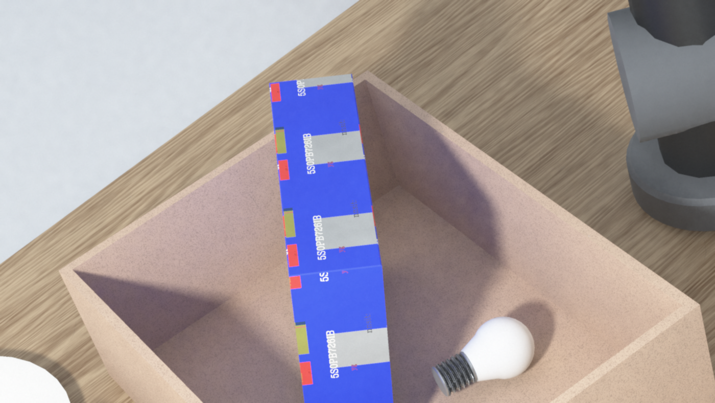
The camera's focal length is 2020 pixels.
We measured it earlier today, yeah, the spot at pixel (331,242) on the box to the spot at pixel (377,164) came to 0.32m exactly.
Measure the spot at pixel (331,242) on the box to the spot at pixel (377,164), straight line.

0.32m

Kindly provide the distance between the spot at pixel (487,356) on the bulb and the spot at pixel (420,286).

0.14m

